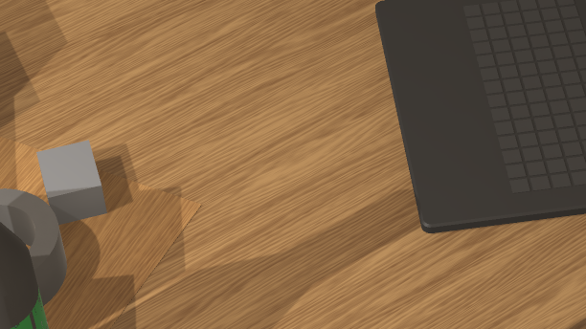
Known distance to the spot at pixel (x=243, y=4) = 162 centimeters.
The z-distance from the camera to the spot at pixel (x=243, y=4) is 162 centimeters.
